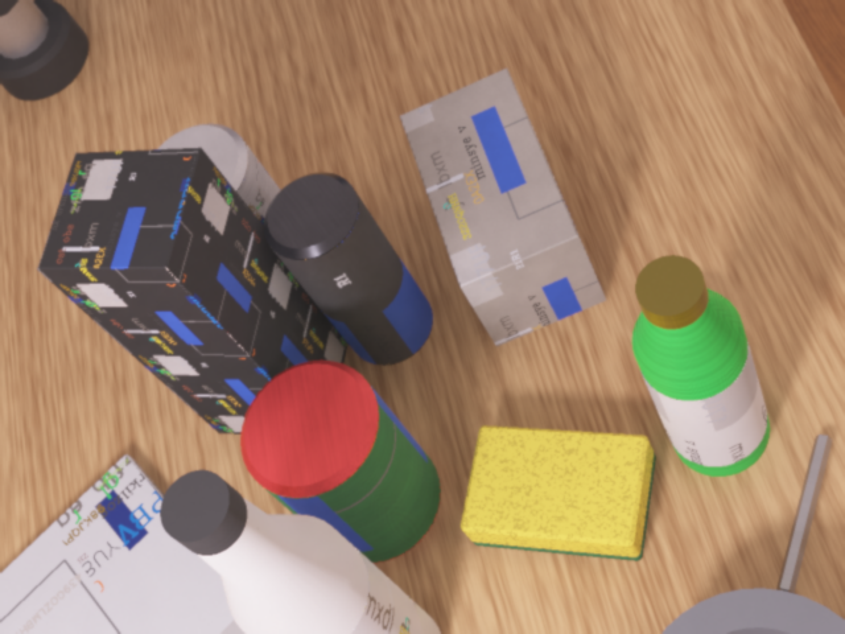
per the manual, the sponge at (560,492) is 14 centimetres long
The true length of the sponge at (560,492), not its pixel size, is 14 centimetres.
